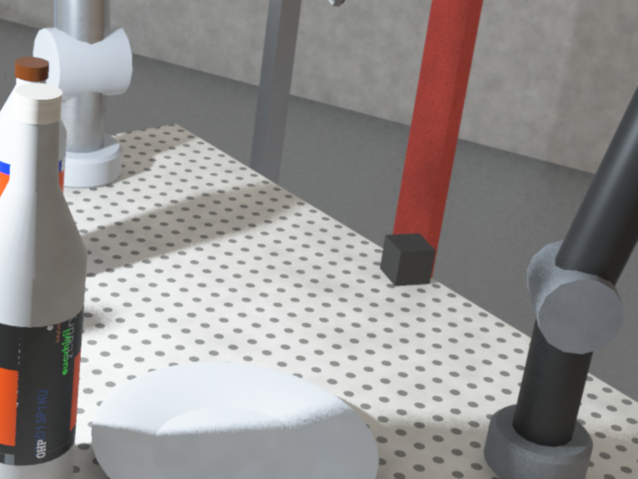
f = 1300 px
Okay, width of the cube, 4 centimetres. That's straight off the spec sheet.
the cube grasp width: 4 centimetres
